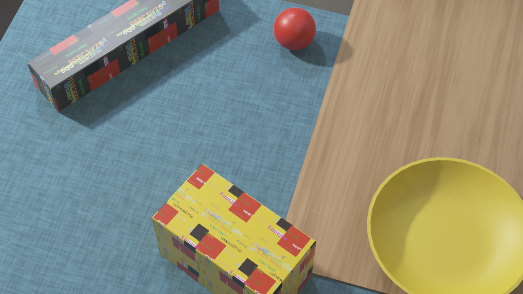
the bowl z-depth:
80 cm
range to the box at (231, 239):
72 cm
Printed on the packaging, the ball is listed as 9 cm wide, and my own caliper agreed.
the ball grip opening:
9 cm
